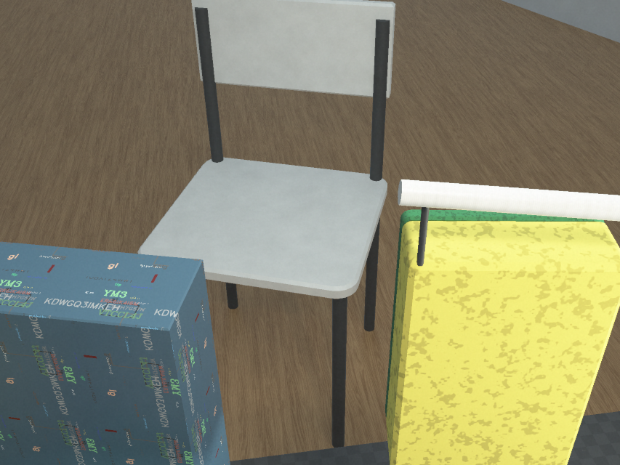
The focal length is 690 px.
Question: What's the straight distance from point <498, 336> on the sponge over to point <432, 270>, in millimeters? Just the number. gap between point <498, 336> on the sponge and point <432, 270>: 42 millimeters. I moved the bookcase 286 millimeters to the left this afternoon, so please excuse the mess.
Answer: 42

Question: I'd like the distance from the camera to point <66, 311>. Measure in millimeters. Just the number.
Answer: 354

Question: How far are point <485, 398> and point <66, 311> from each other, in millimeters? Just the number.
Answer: 210

